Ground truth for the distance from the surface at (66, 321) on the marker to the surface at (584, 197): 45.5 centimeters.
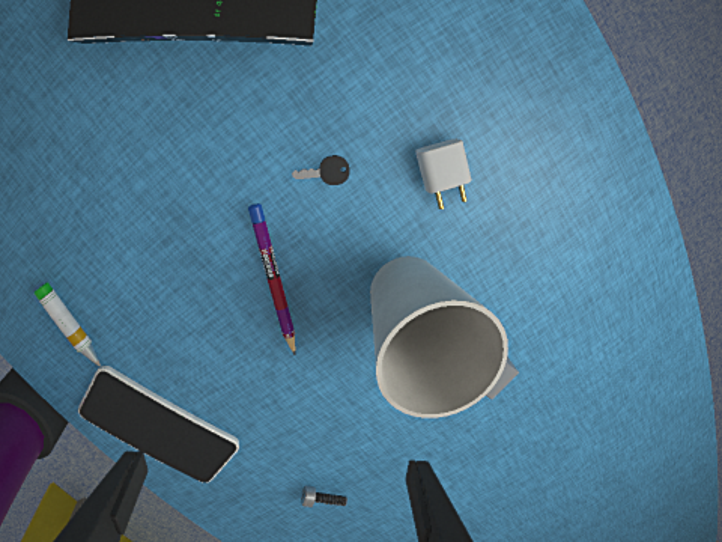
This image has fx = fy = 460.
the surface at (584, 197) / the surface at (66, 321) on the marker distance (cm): 45.5
